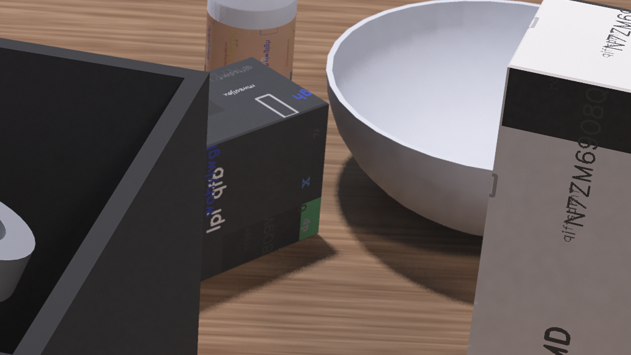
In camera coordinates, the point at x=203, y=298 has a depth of 33.4 in.
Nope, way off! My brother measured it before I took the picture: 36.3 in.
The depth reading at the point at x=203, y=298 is 36.3 in.
